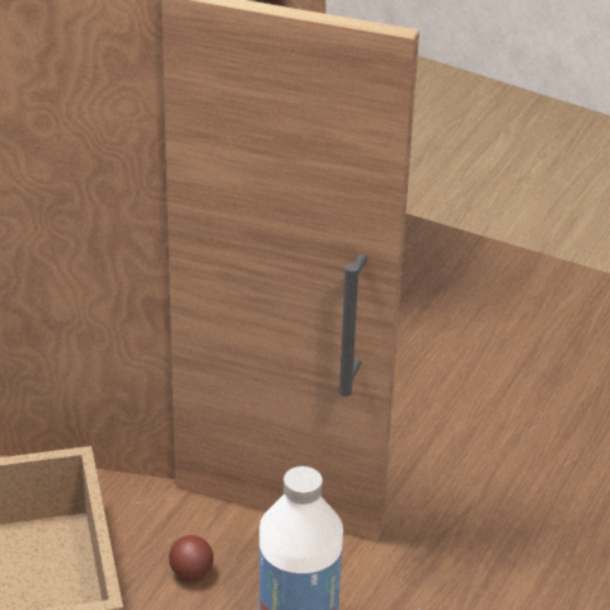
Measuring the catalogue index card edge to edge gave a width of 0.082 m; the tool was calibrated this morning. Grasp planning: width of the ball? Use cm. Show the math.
Depth: about 146.6 cm
Edges: (169, 557), (212, 557)
Span in pixels = 212 - 169 = 43 px
Focal length: about 1680 px
True span = depth * span in pixels / focal length = 146.6 * 43 / 1680 = 3.8 cm
